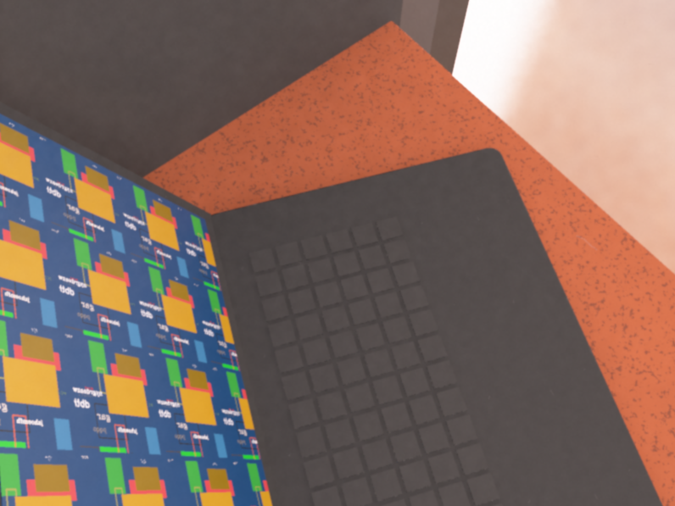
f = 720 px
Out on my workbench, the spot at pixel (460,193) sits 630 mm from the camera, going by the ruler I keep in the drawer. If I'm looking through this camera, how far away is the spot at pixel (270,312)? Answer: ~579 mm
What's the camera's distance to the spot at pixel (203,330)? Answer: ~526 mm
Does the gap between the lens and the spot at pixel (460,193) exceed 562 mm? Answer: yes
